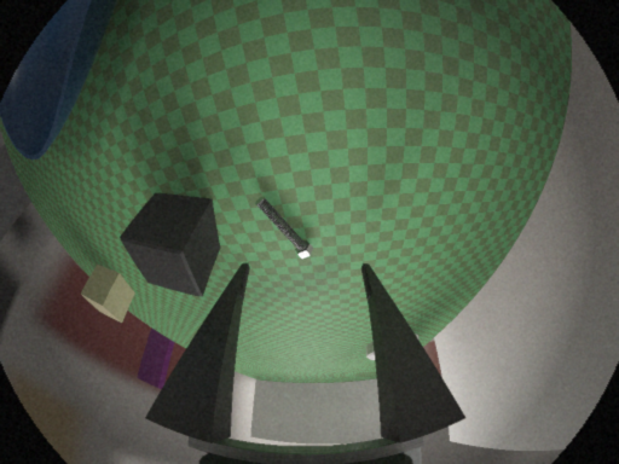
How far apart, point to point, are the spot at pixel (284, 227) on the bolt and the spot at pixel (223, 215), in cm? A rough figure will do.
4 centimetres
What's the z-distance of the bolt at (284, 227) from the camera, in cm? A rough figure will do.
11 centimetres
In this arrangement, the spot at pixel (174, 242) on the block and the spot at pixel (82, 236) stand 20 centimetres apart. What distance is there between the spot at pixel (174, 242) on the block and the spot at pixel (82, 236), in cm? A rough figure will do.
20 centimetres
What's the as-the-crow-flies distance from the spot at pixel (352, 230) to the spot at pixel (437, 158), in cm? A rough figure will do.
6 centimetres
